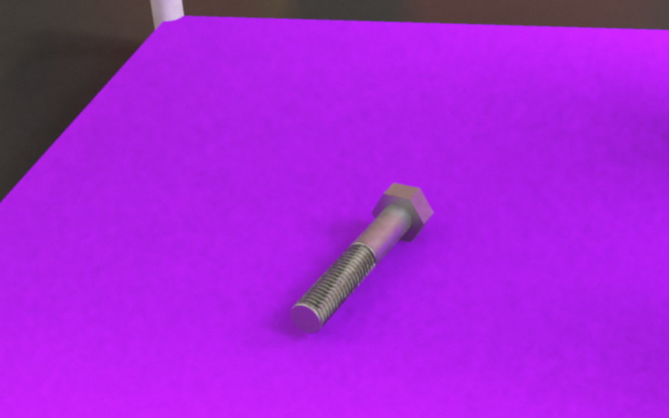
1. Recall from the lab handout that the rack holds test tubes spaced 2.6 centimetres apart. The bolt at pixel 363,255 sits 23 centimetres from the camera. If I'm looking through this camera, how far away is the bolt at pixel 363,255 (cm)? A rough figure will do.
Relative to the camera, the bolt at pixel 363,255 sits at a depth of 23 centimetres.
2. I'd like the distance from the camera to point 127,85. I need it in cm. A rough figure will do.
Point 127,85 sits 32 centimetres from the camera.
